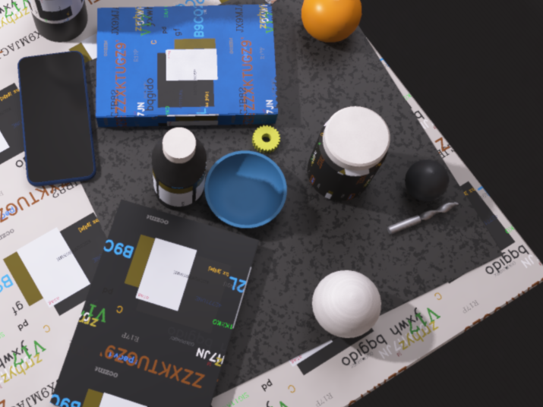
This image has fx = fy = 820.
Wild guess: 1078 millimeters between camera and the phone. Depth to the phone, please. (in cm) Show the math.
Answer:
Physical size ≈ 7.3 cm
Edges: (22, 122), (90, 114)
Size in the image = sqrt((90 - 22)^2 + (122 - 114)^2) = 68 px
Distance from the camera = focal length * physical size / size in the image = 820 * 7.3 / 68 = 88.0 cm
